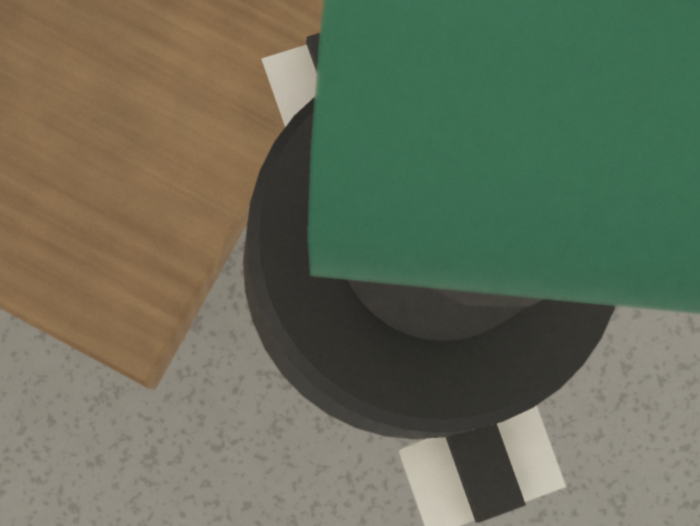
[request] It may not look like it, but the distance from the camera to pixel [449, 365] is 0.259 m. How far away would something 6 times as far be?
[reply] 1.554 m.
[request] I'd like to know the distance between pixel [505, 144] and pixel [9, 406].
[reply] Roughly 0.935 m.
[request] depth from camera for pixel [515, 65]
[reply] Roughly 0.136 m.
